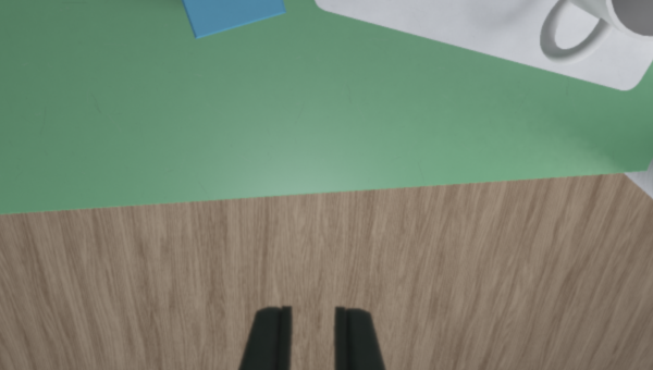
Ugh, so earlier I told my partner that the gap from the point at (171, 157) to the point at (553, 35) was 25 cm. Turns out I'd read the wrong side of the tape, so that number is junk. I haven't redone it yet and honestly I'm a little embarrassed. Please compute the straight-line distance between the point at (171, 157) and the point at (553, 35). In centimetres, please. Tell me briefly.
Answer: About 28 cm apart.
